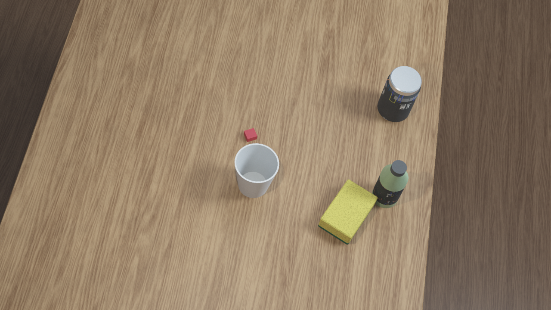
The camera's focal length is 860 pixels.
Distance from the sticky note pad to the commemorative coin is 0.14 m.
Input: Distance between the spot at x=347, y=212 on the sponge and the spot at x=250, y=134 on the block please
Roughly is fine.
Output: Around 0.3 m, point to point.
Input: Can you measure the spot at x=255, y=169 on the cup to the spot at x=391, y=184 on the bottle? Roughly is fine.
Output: Approximately 0.3 m.
